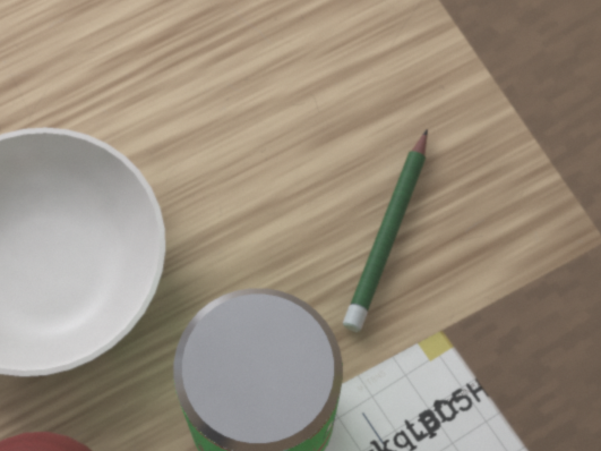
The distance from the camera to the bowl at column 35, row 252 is 66 centimetres.
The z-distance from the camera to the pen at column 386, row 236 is 66 centimetres.
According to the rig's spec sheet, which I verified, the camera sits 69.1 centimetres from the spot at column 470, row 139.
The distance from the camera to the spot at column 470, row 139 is 69.1 centimetres.
